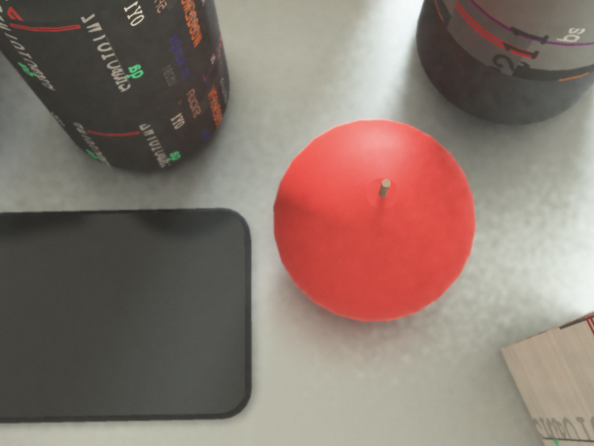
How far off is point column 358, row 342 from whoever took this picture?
The range from the camera to point column 358, row 342 is 279mm.
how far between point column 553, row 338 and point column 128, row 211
Between point column 553, row 338 and point column 128, row 211, the distance is 157mm.
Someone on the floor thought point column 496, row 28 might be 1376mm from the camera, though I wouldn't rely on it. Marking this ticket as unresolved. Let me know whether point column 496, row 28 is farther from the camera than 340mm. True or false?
false
